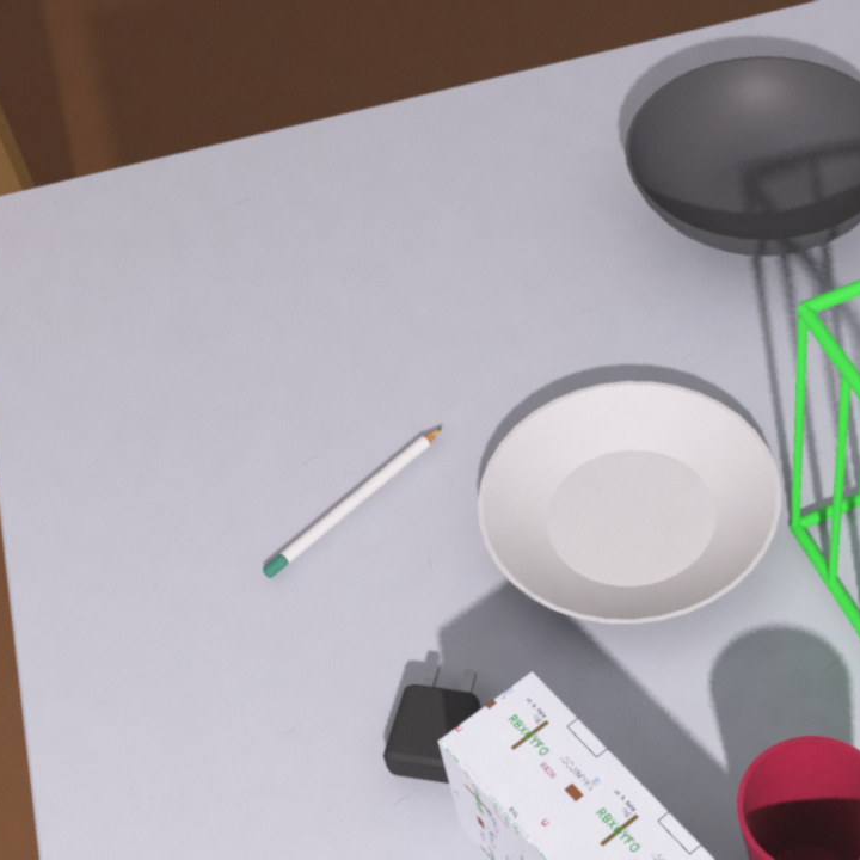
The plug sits 96.6 centimetres from the camera.
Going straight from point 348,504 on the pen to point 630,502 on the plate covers 17.5 centimetres.
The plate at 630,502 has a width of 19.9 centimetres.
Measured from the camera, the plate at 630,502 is 117.8 centimetres away.
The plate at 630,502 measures 19.9 centimetres across.
